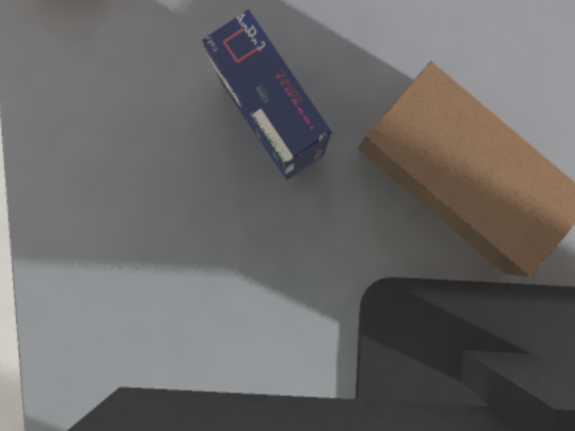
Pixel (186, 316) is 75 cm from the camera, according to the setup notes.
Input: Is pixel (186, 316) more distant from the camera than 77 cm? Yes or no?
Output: no
